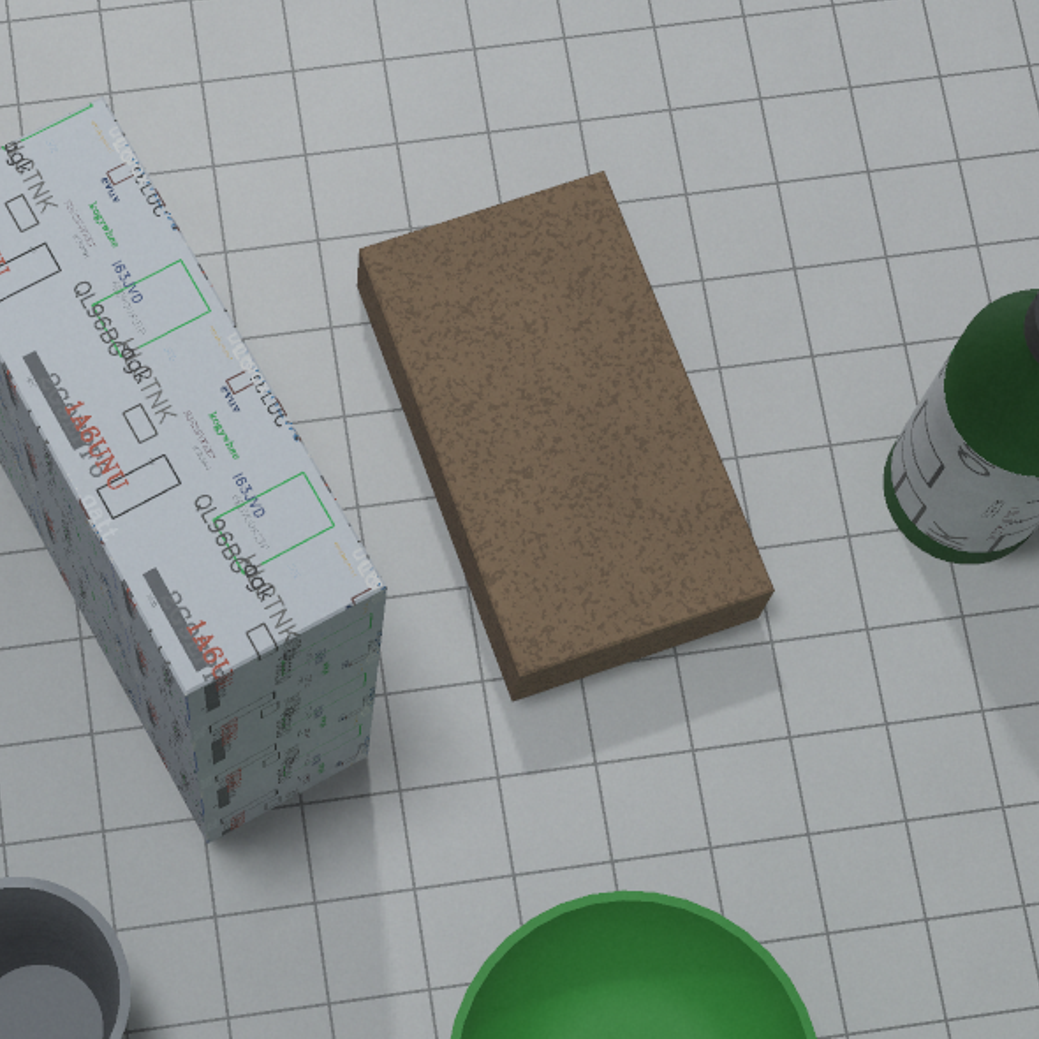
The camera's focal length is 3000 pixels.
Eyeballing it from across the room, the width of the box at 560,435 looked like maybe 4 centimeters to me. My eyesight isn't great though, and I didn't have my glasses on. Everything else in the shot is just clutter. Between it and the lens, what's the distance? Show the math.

Real span ≈ 8.9 cm
Edge pixels: (429, 481), (690, 384)
Apparent span = √((690 - 429)² + (481 - 384)²) = 278 px
Depth = focal length × real span / apparent span = 3000 × 8.9 / 278 = 96.0 cm
